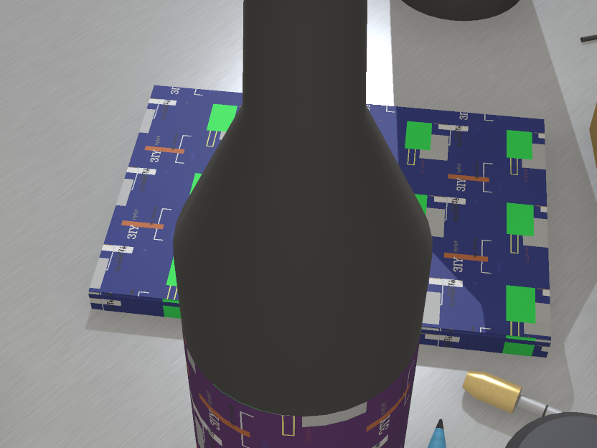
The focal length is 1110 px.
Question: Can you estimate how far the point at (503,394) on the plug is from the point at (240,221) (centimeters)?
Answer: about 24.3 cm

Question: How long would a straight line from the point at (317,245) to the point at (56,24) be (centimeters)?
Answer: about 44.5 cm

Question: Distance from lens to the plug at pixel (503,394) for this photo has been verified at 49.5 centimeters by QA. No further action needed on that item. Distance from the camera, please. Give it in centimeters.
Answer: 49.5 cm

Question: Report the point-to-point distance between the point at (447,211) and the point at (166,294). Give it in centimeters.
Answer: about 14.9 cm

